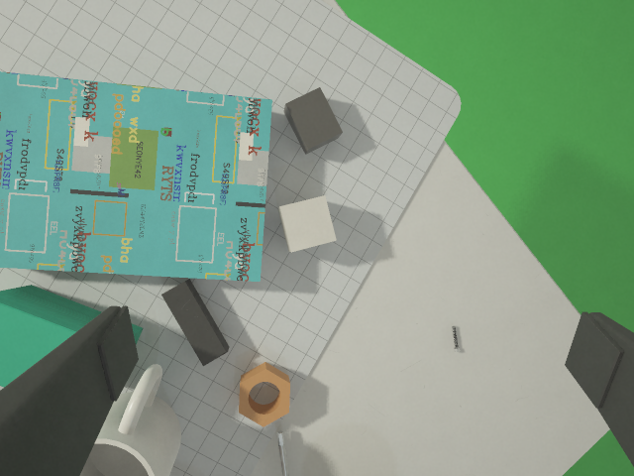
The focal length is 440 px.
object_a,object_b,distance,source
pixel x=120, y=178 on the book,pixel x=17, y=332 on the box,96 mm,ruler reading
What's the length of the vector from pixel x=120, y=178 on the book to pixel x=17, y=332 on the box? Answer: 96 mm
